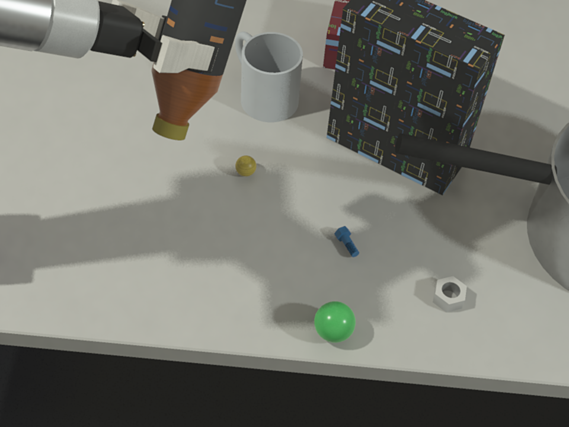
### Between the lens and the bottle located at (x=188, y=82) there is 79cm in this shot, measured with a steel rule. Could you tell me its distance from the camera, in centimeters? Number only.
79

